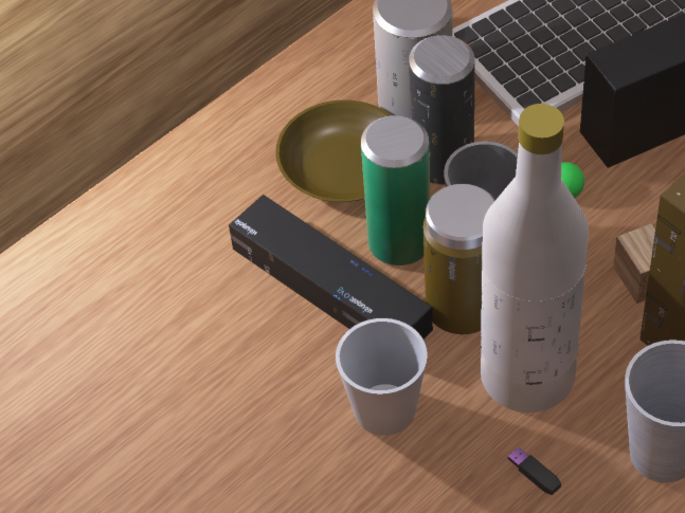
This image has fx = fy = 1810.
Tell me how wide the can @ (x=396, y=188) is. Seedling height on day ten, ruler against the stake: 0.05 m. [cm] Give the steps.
Depth: about 143.3 cm
Opposite edges: (364, 193), (428, 188)
Size in the image = sqrt((428 - 364)^2 + (193 - 188)^2) = 64 px
Physical size = depth * size in the image / focal length = 143.3 * 64 / 1810 = 5.1 cm
